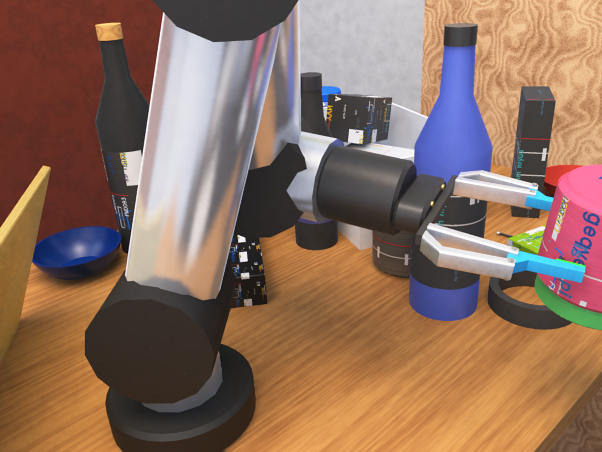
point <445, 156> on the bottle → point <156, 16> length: 871 mm
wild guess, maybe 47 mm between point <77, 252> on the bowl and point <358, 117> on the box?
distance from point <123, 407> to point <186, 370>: 90 mm
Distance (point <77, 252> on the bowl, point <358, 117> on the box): 455 mm
